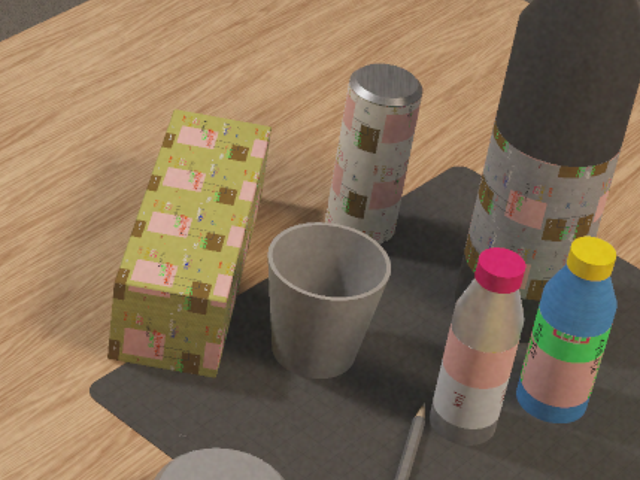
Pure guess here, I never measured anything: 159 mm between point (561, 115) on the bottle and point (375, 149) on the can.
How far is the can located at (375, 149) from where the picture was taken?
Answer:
Around 1290 mm.
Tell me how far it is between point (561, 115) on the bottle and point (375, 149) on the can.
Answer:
I'd say 169 mm.
